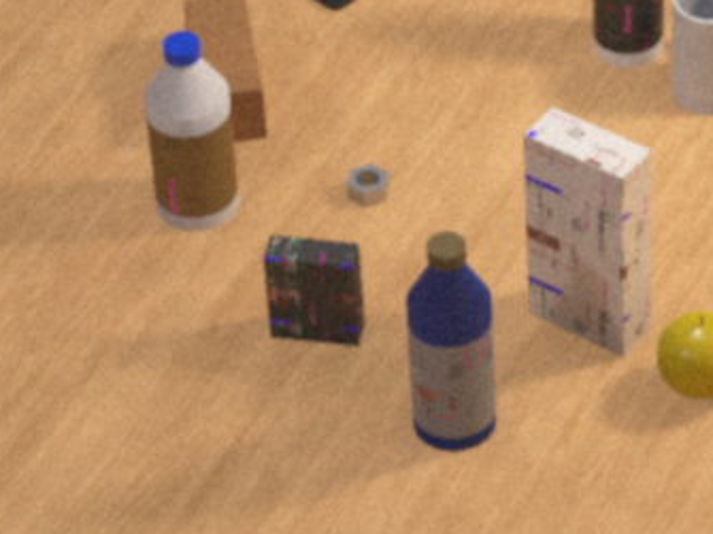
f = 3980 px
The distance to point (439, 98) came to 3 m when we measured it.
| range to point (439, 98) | 3 m |
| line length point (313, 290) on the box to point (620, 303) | 0.2 m |
